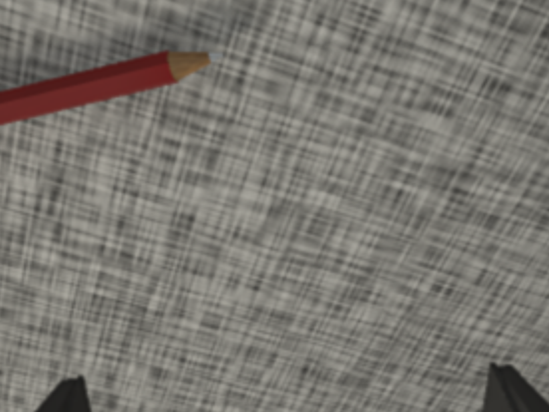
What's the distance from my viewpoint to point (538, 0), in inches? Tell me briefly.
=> The depth of point (538, 0) is 5.6 in.
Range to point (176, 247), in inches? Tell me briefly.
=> Relative to the camera, point (176, 247) sits at a depth of 7.1 in.
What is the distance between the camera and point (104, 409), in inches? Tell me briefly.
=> Along the camera's viewing axis, point (104, 409) is 8.5 in out.
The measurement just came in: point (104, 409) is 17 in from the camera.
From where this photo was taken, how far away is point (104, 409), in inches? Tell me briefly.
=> The depth of point (104, 409) is 17 in.
